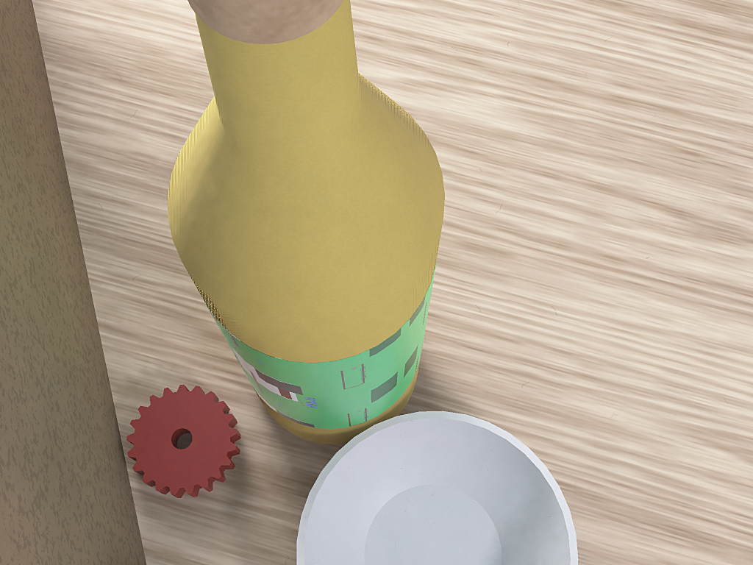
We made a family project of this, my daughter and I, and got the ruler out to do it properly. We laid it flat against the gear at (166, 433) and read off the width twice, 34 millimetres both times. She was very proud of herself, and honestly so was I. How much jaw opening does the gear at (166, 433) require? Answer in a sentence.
The answer is 34 millimetres.

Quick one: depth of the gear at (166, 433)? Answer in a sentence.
The camera is 308 millimetres from the gear at (166, 433).

